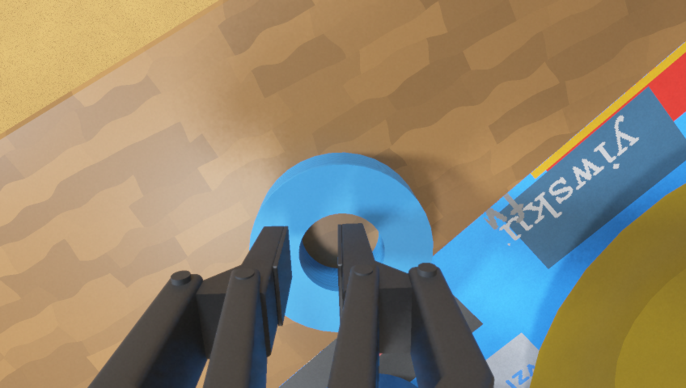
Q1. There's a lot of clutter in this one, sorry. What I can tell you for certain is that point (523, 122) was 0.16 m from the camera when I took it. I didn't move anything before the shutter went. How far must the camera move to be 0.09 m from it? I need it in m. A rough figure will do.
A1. 0.07 m

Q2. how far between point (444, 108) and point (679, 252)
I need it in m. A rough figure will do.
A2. 0.11 m

